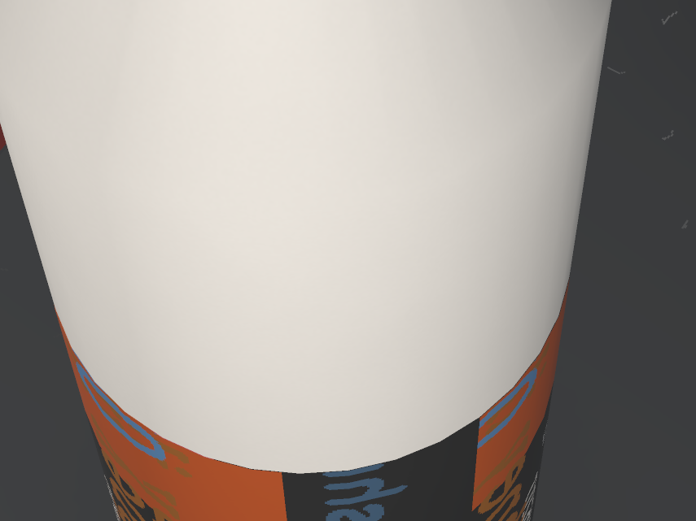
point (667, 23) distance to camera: 54.9 centimeters
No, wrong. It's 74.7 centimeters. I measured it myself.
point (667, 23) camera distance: 74.7 centimeters
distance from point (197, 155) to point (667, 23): 44.6 centimeters
